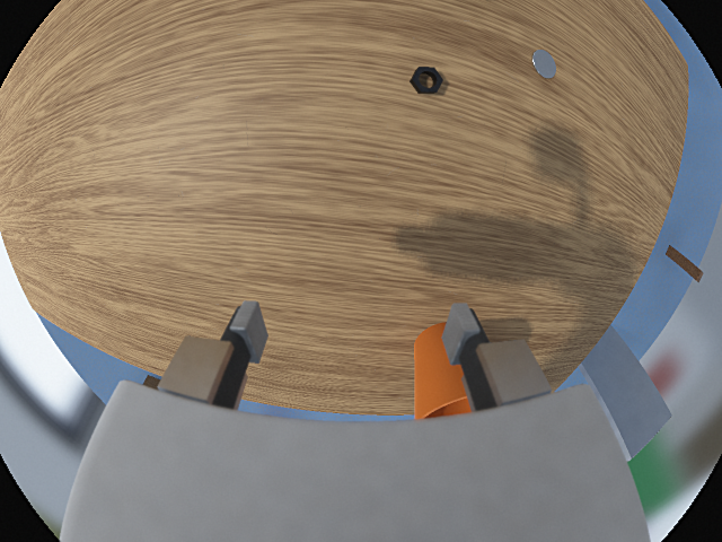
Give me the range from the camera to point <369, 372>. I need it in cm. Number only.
25.5
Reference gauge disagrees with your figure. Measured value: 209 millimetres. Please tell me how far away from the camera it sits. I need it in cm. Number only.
20.9
